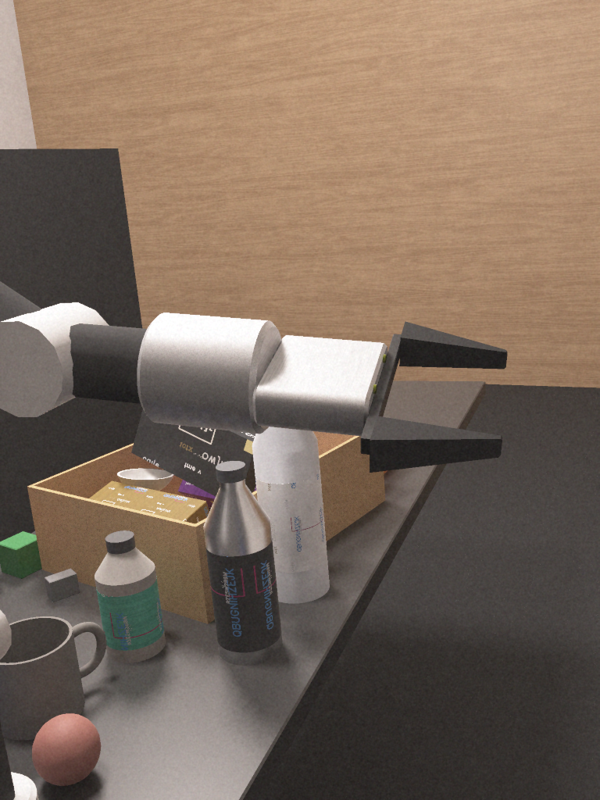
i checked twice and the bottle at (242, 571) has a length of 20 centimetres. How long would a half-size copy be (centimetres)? Going by the figure you gave, it's 10 cm.
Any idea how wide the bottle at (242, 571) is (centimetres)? 6.2 cm
